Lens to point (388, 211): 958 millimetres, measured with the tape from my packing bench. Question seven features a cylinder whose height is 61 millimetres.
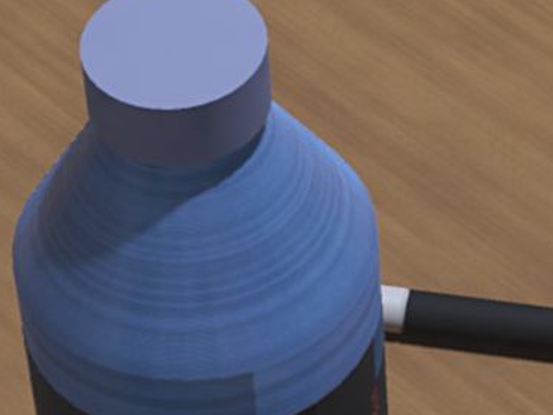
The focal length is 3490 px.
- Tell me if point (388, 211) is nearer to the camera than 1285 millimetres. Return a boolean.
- True
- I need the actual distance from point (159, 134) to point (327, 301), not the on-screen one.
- Approximately 58 millimetres.
